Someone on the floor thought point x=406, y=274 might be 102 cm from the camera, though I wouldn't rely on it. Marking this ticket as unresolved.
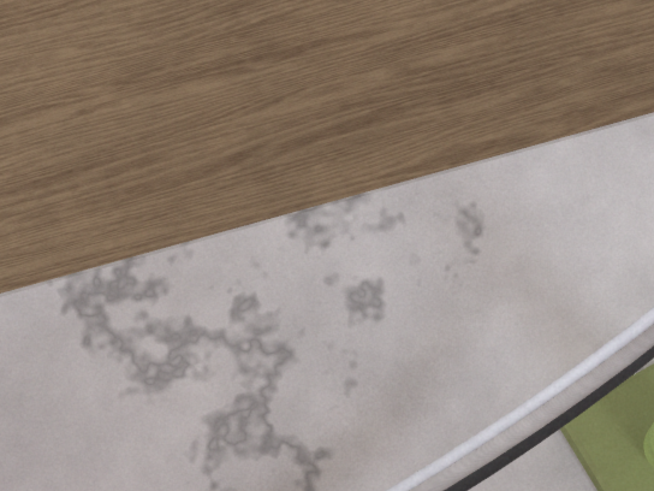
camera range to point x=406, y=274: 77 cm
